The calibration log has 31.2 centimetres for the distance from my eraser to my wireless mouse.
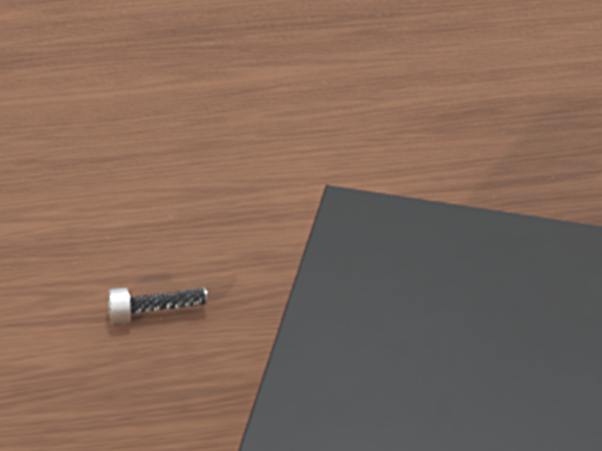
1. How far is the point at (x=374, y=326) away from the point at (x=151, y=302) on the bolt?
A straight line from the point at (x=151, y=302) on the bolt to the point at (x=374, y=326) would be 15.9 centimetres long.
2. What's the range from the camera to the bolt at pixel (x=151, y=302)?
Relative to the camera, the bolt at pixel (x=151, y=302) sits at a depth of 68.7 centimetres.
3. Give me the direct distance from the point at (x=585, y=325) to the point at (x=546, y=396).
Between the point at (x=585, y=325) and the point at (x=546, y=396), the distance is 3.9 centimetres.
